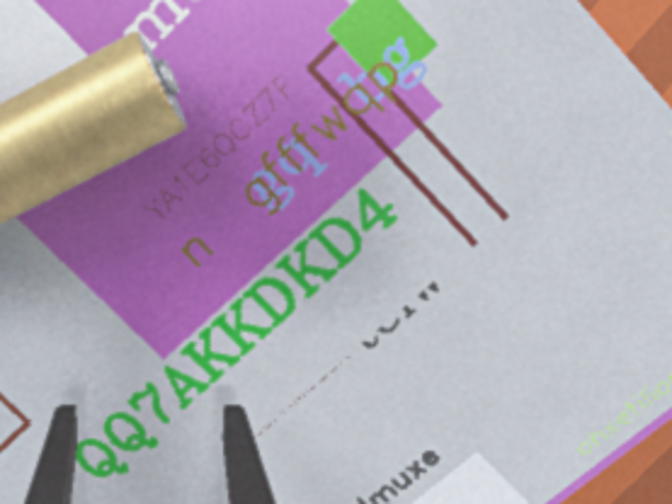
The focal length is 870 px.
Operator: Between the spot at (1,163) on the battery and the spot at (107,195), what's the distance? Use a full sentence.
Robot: As the crow flies, the spot at (1,163) on the battery to the spot at (107,195) is 0.02 m.
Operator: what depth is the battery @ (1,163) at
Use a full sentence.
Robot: The distance from the camera to the battery @ (1,163) is 0.104 m.
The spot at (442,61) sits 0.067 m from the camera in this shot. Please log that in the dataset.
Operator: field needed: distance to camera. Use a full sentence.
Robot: The distance from the camera to the spot at (442,61) is 0.067 m.
